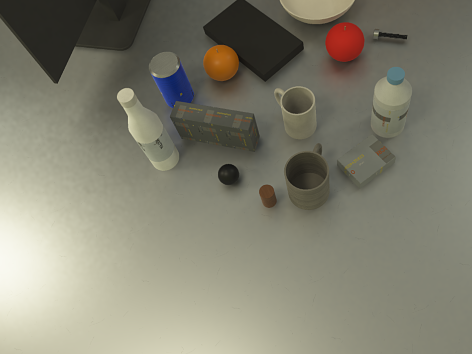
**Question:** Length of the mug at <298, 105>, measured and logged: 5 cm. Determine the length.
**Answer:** 5 cm.

